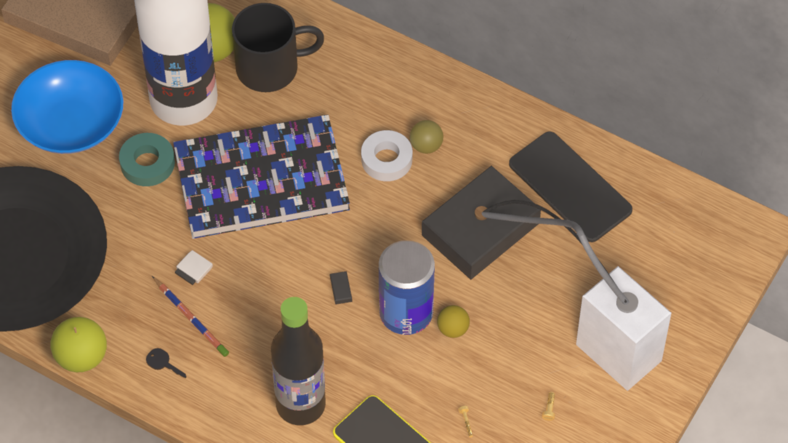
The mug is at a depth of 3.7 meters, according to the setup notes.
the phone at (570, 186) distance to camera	3.56 meters
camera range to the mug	3.7 meters
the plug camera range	3.49 meters
